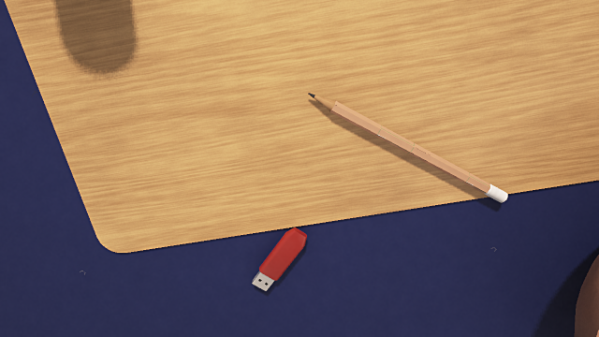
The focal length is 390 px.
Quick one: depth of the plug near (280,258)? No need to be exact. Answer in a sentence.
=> The distance from the camera to the plug near (280,258) is 11 in.
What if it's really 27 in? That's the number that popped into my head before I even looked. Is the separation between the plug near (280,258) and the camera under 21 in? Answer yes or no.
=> Yes
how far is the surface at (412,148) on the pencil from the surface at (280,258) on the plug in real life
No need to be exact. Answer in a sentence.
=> As the crow flies, the surface at (280,258) on the plug to the surface at (412,148) on the pencil is 4 in.
